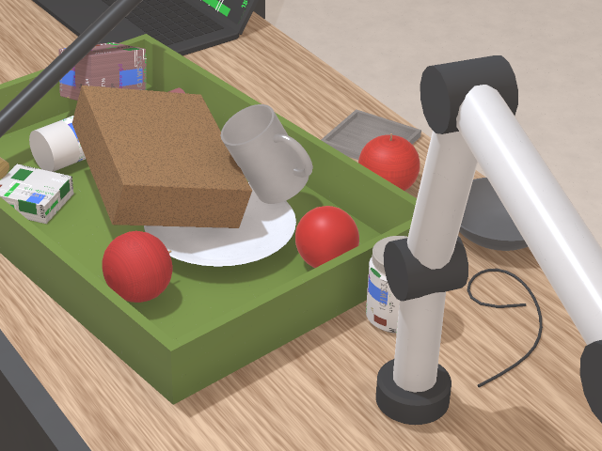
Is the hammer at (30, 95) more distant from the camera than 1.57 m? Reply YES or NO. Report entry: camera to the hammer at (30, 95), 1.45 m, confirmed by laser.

NO

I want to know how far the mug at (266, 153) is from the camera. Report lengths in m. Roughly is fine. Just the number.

1.35

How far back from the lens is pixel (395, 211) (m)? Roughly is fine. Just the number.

1.36

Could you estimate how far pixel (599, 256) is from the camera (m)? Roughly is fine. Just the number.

0.8

